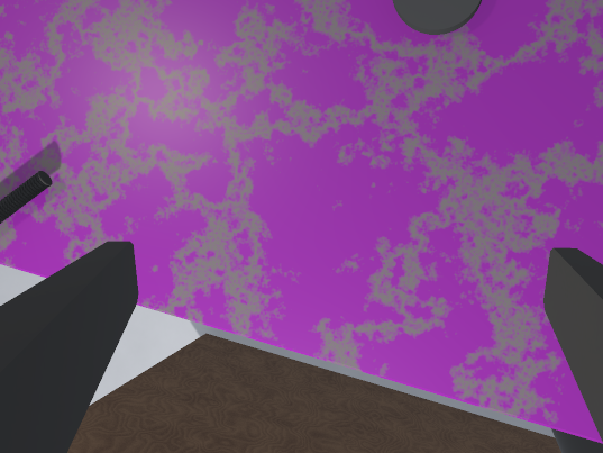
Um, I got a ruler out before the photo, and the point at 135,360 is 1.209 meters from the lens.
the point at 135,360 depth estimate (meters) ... 1.209
